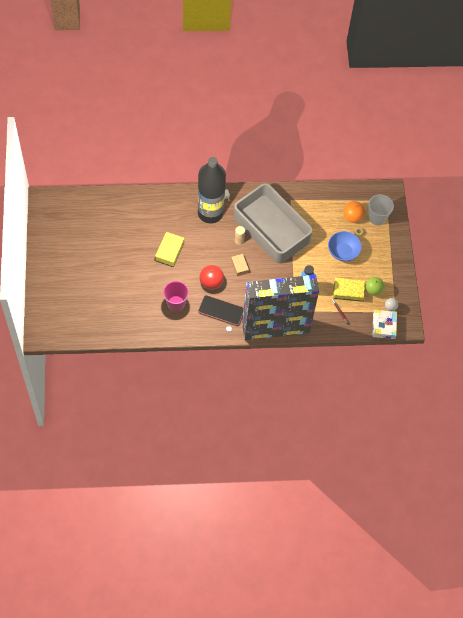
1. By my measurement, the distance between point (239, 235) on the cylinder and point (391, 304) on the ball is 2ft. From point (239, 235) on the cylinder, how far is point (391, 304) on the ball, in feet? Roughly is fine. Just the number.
2
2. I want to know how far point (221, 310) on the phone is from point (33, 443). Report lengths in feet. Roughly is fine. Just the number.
3
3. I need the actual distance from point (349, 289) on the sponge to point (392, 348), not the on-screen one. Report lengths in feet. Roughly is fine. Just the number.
3
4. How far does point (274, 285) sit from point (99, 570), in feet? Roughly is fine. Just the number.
5
